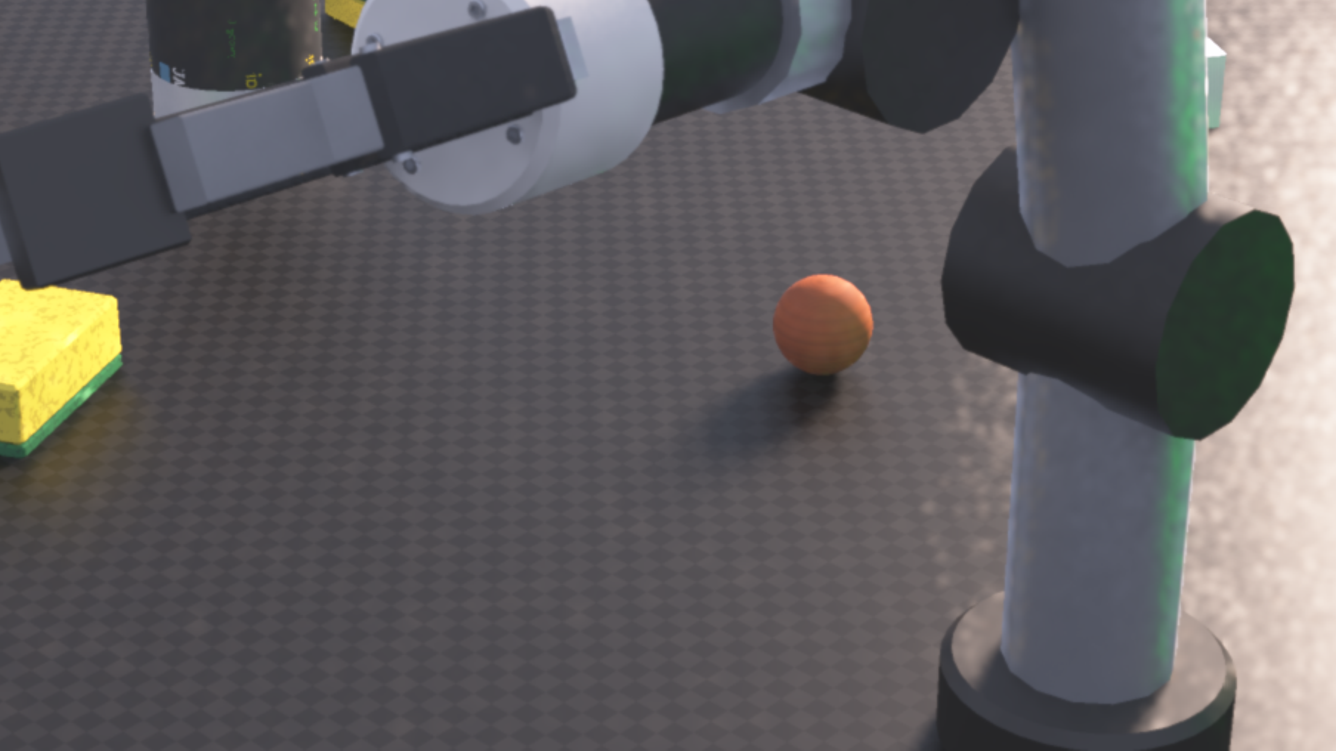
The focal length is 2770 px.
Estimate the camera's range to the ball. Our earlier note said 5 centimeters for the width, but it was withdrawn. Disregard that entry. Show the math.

Real size ≈ 4.1 cm
Opposite edges: (773, 325), (871, 325)
Apparent size = 871 - 773 = 98 px
Distance from the camera = focal length × real size / apparent size = 2770 × 4.1 / 98 = 115.9 cm
